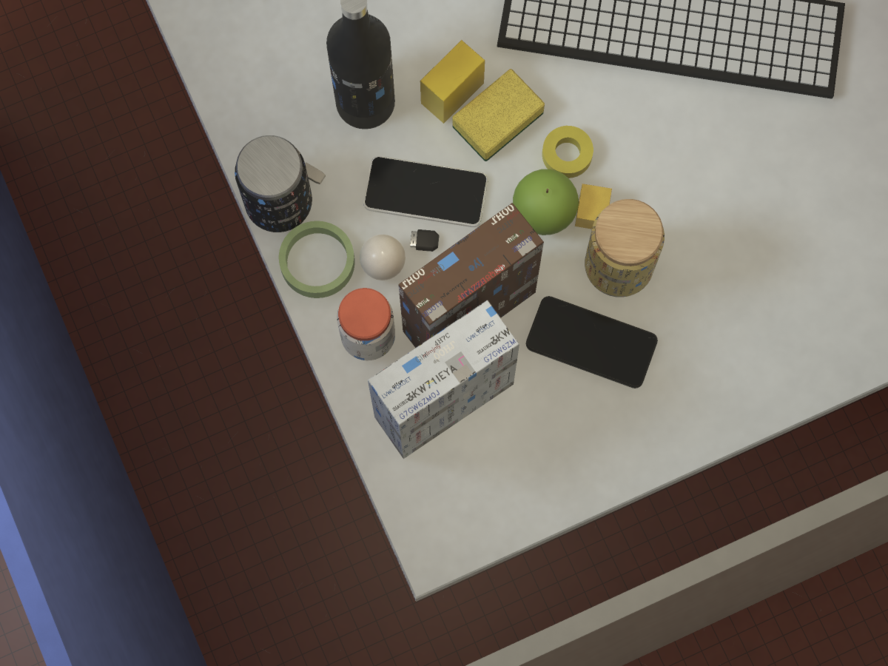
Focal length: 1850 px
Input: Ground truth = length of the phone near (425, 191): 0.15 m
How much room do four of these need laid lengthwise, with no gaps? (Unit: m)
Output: 0.6 m
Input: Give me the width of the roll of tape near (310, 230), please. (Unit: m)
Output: about 0.09 m
